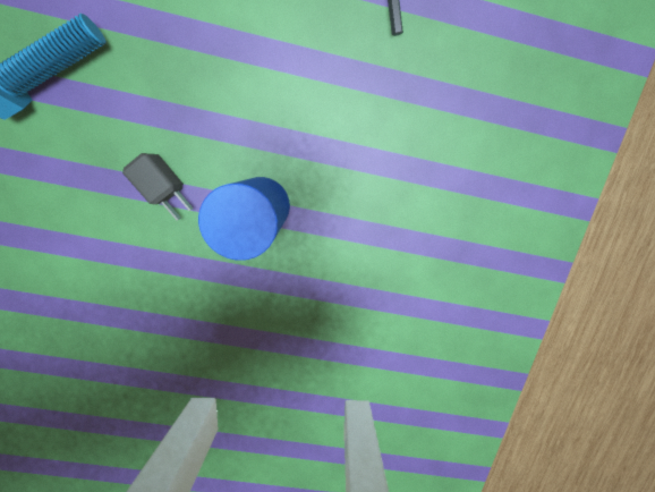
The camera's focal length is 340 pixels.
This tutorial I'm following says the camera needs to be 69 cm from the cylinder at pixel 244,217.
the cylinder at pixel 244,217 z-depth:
20 cm.
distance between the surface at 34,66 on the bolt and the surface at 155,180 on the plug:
10 cm.
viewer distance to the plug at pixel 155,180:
25 cm.
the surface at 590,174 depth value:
28 cm.
